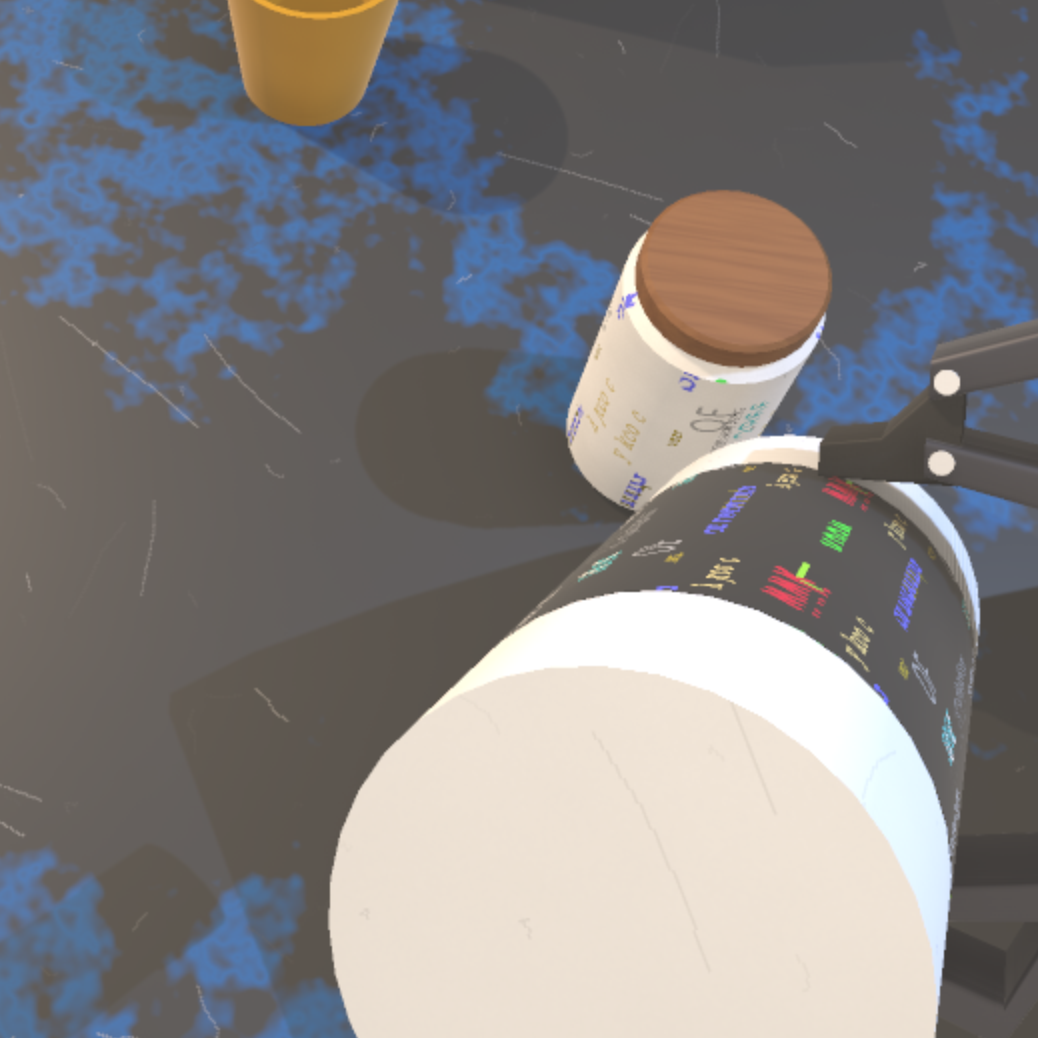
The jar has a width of 7.3 centimetres.
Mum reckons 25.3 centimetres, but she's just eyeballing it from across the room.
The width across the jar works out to 7.3 centimetres.
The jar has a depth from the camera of 64.7 centimetres.
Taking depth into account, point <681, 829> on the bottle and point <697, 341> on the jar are 44.6 centimetres apart.
